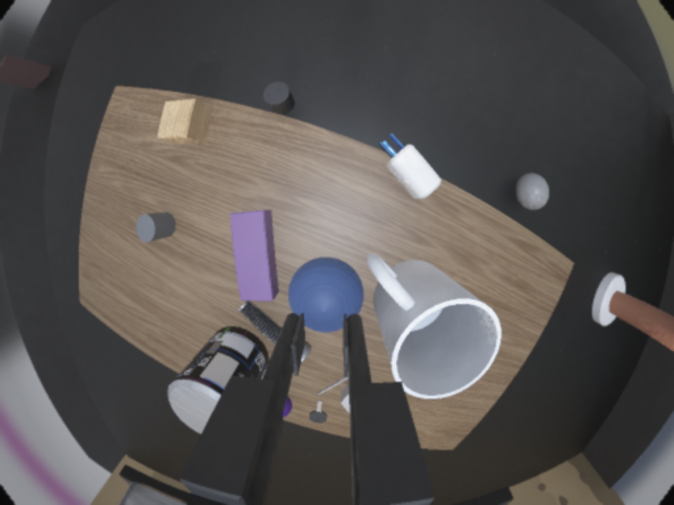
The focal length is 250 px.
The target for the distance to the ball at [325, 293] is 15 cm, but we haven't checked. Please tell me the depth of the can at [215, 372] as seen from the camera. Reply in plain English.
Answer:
Seen from the camera, the can at [215, 372] lies at a depth of 18.1 cm.
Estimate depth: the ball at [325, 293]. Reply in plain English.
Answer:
The distance between the lens and the ball at [325, 293] is 18.8 cm.
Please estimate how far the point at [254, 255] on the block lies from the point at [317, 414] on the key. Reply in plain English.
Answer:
A string stretched from the point at [254, 255] on the block to the point at [317, 414] on the key would measure 22.7 cm.
